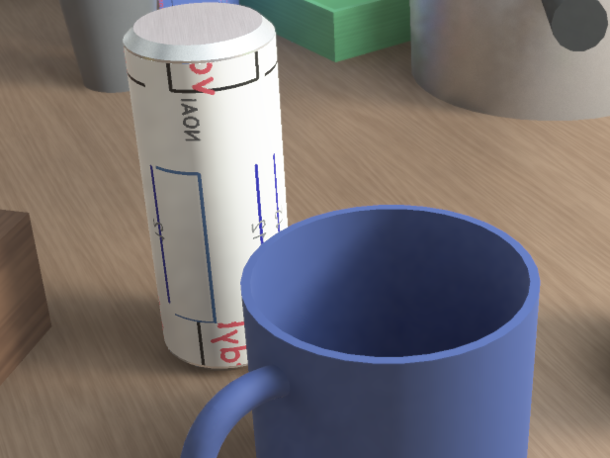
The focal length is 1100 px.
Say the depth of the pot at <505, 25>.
60.9 centimeters
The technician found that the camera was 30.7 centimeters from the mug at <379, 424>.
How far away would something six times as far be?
184.2 centimeters
